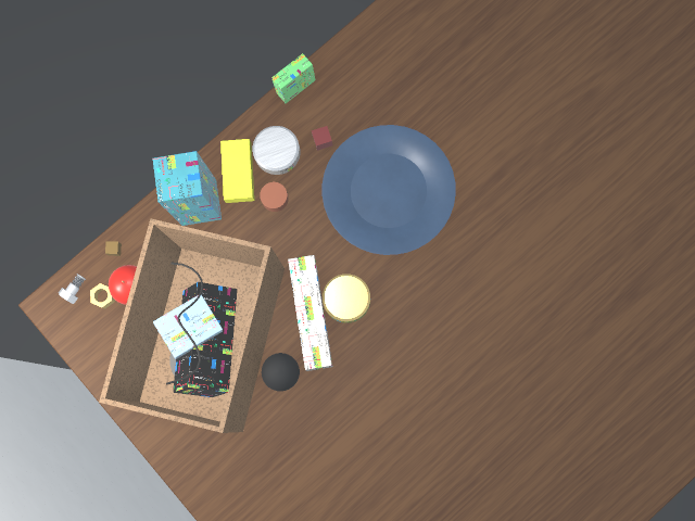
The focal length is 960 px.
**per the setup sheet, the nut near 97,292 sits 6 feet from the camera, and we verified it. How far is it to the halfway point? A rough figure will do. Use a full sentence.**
That comes to 3 feet.

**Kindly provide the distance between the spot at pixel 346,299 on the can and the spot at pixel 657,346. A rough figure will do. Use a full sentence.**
The 3D distance between the spot at pixel 346,299 on the can and the spot at pixel 657,346 comes to 2 feet.

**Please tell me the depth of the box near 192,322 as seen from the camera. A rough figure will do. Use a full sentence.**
The distance from the camera to the box near 192,322 is 5 feet.

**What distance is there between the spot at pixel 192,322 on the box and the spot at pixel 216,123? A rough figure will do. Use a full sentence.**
The spot at pixel 192,322 on the box and the spot at pixel 216,123 are 4 feet apart.

